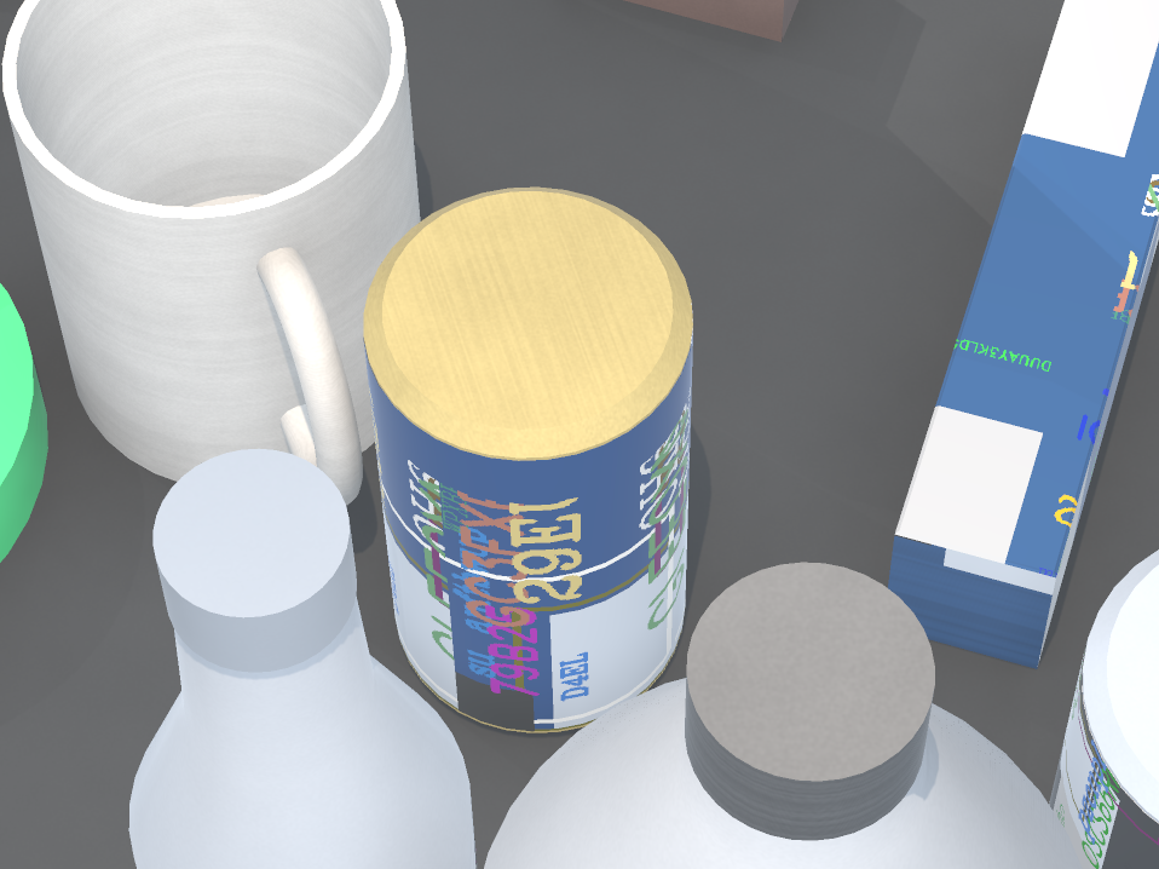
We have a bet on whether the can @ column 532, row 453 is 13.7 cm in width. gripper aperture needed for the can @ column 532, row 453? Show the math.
Depth ≈ 68.7 cm
Edge pixels: (378, 460), (688, 460)
Size in pixels = 688 - 378 = 310 px
Focal length ≈ 3340 px
Actual size = depth · size in pixels / focal length = 68.7 · 310 / 3340 = 6.4 cm
